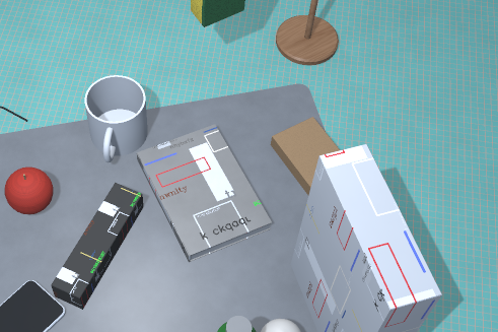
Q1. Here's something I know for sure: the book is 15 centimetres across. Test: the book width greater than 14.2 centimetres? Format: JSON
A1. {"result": true}

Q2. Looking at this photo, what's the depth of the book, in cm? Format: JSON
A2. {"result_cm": 130.9}

